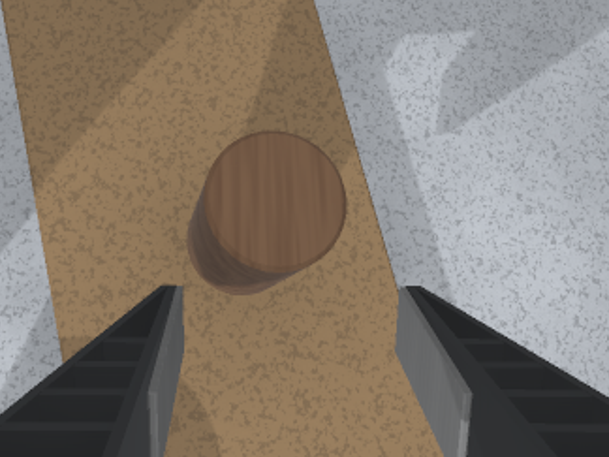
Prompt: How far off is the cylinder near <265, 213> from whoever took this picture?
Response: 12.4 cm

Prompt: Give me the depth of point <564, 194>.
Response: 23.7 cm

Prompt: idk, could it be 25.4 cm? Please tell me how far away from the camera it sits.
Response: 23.7 cm

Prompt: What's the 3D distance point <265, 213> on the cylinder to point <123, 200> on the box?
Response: 5.7 cm

